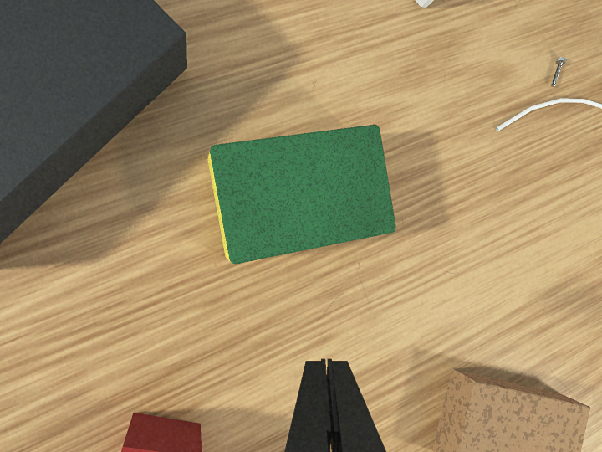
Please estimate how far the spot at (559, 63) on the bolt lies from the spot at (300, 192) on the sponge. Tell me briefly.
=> 25.6 cm
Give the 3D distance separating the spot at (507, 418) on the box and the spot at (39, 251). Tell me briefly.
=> They're about 33.2 cm apart.
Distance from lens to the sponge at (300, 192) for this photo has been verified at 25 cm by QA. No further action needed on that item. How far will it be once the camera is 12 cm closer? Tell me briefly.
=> It works out to 13 cm.
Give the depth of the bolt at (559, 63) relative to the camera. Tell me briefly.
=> That's 33.8 cm.
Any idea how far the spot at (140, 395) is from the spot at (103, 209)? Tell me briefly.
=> I get 11.7 cm.
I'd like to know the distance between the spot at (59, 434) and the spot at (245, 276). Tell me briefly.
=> It comes to 14.2 cm.
